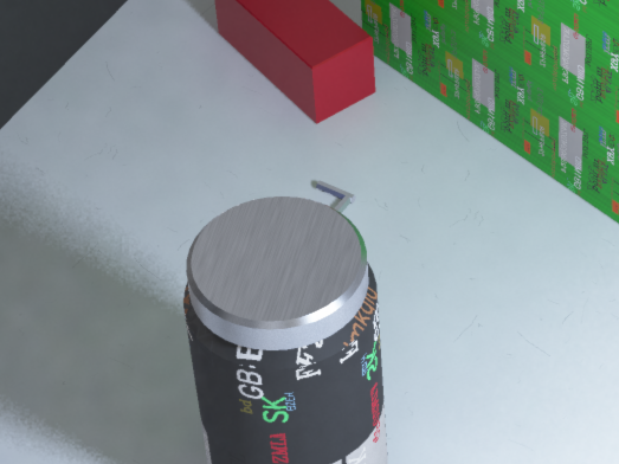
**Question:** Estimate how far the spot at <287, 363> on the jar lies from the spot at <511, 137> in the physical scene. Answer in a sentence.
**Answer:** They're about 0.245 m apart.

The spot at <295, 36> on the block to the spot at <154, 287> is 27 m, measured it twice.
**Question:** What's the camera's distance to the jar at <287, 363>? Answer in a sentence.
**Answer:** The depth is 0.817 m.

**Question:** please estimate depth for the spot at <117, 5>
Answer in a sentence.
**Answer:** Its depth is about 1.111 m.

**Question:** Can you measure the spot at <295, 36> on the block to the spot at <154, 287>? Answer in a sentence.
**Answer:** About 0.135 m, going by the photo. Is 27 m a typo?

